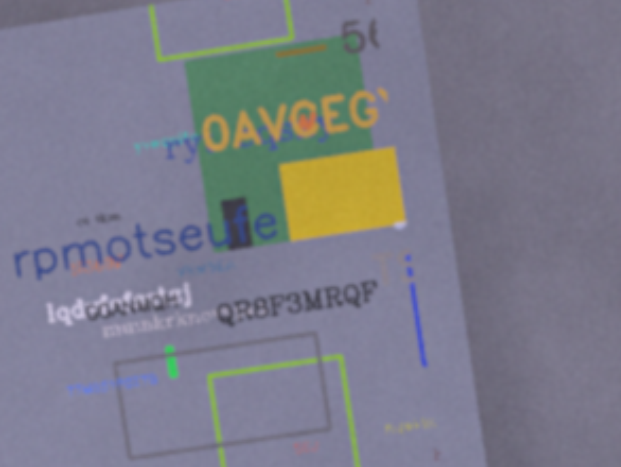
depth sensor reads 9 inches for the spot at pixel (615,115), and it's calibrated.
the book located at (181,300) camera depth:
8 inches
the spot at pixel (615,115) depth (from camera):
9 inches
